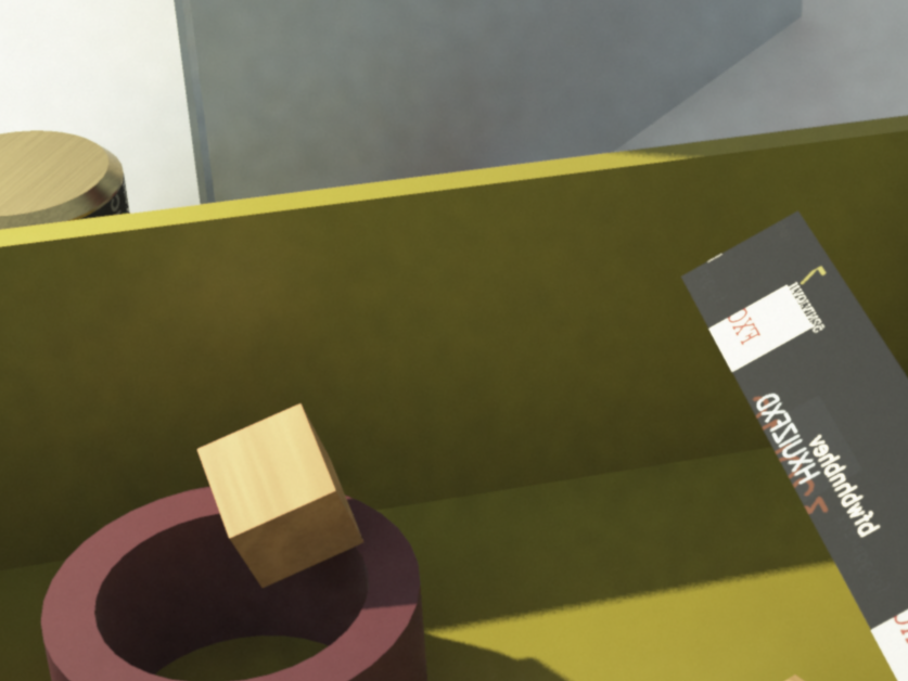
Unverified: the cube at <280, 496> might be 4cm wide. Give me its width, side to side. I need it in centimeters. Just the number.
3.3
